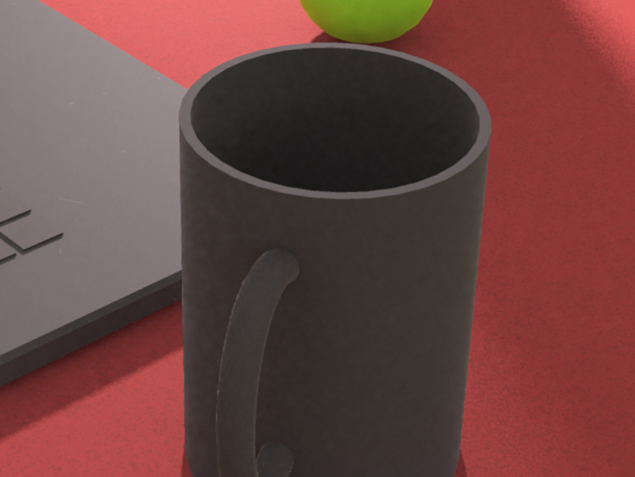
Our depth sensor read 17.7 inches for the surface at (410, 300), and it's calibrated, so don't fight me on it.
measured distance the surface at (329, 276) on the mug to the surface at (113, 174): 8 inches.
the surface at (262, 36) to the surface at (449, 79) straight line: 10.9 inches.
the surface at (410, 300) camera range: 17.7 inches.
